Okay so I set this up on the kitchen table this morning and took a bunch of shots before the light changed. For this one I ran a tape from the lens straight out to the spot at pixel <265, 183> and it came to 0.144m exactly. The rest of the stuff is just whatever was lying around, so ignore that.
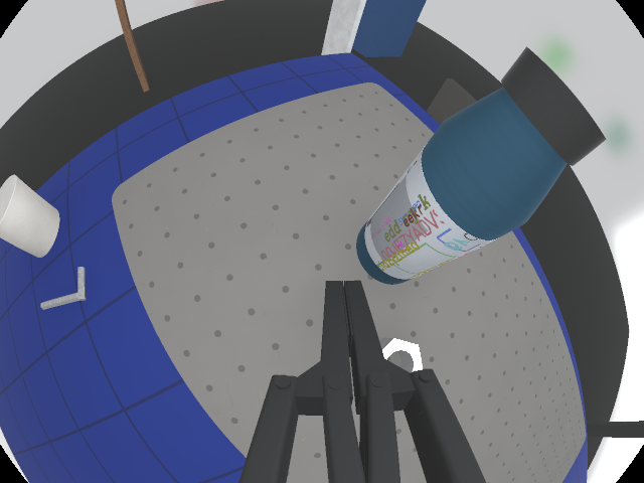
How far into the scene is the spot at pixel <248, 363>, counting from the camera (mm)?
106
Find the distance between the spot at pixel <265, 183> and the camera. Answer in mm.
144
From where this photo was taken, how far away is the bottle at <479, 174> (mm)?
51
